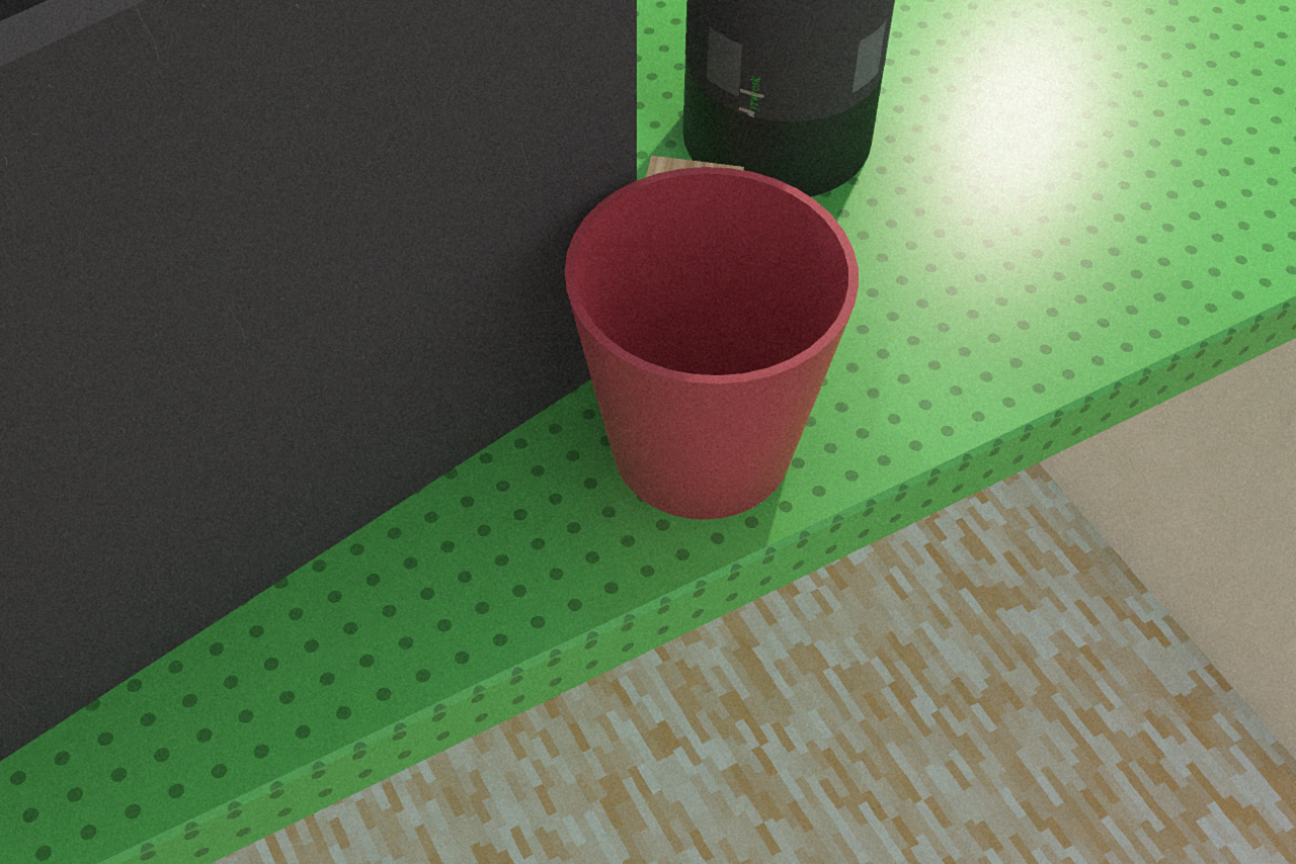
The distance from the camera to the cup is 52.9 cm.
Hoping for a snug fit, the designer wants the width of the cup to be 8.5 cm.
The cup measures 8.1 cm across.
